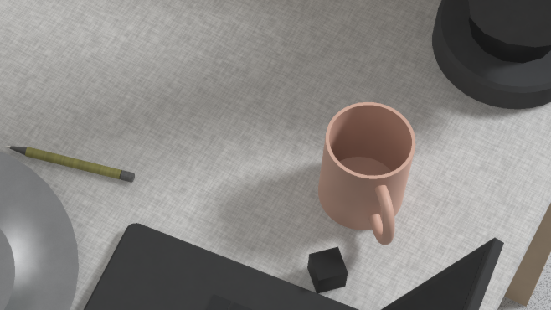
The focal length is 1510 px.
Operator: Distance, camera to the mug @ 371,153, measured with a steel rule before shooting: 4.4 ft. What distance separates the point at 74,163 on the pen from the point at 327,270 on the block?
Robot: 0.8 ft
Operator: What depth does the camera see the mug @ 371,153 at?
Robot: No need to estimate: it's 4.4 ft.
